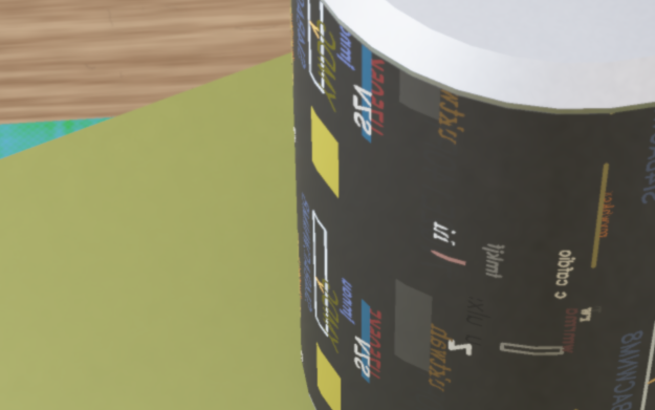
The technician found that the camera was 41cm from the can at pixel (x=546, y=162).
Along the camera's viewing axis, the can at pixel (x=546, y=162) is 41cm out.
